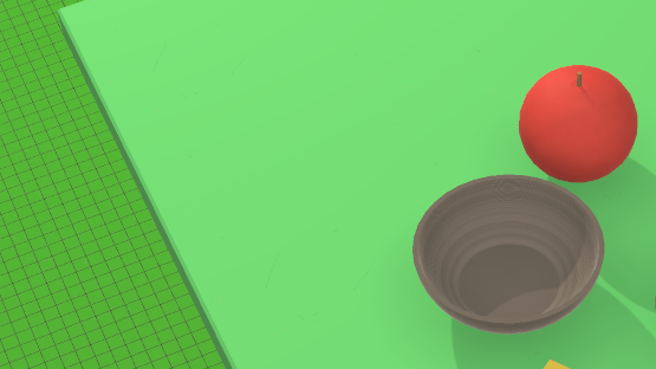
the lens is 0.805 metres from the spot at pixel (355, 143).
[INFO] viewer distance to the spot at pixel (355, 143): 0.805 metres.
